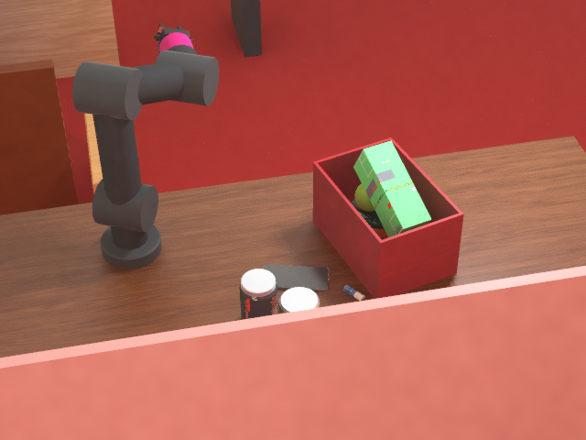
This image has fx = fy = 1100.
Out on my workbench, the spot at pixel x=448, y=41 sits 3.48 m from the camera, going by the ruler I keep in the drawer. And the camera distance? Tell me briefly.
Using the given value, 3.48 m.

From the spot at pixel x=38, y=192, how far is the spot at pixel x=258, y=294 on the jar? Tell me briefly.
1.24 m

